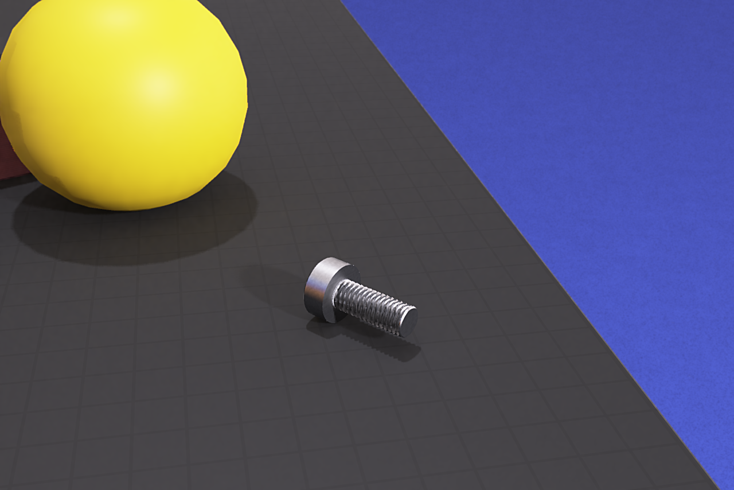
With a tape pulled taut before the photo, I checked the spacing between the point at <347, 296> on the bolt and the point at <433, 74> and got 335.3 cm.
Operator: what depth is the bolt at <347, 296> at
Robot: 21.8 cm
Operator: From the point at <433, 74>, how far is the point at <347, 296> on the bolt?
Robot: 335.3 cm
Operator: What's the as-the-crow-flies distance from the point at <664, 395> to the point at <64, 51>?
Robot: 165 cm
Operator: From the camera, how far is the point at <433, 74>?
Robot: 349.1 cm
